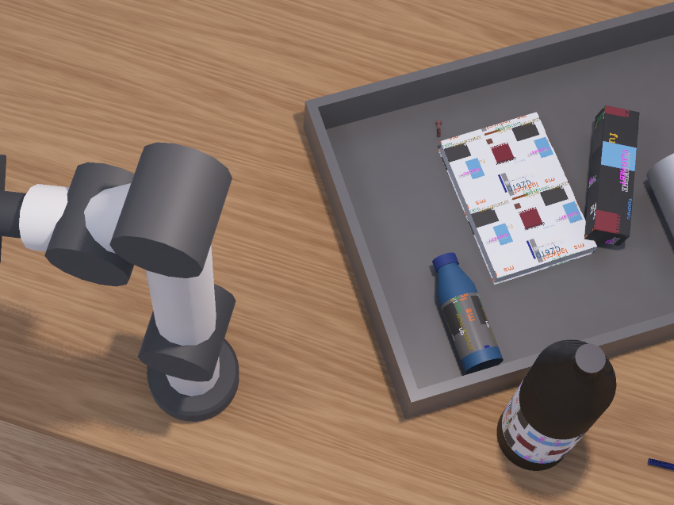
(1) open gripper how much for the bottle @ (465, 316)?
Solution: 0.05 meters
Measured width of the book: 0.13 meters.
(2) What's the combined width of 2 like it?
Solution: 0.26 meters
